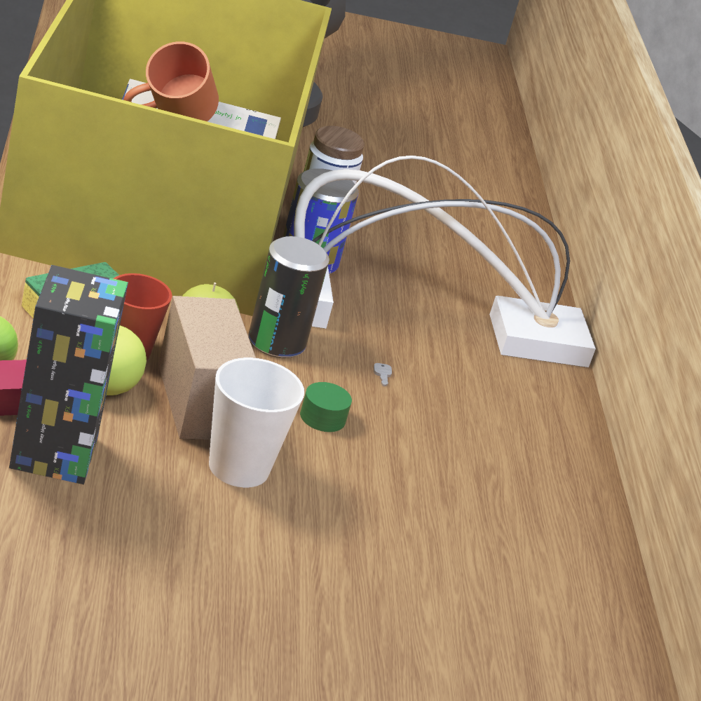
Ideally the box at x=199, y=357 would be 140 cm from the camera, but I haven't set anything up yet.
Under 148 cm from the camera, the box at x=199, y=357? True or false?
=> false
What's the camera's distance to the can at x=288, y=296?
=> around 190 cm
